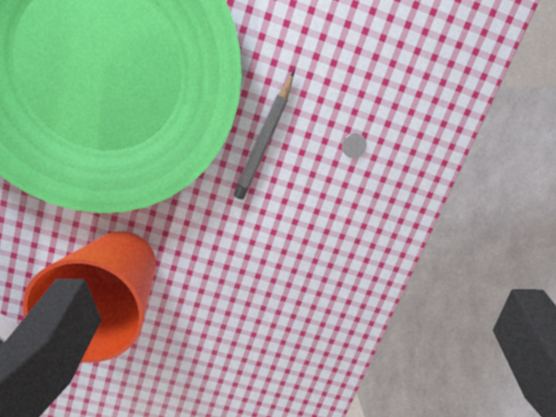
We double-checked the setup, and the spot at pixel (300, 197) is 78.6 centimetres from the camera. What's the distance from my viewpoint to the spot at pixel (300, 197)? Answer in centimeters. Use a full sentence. The range from the camera to the spot at pixel (300, 197) is 78.6 centimetres.
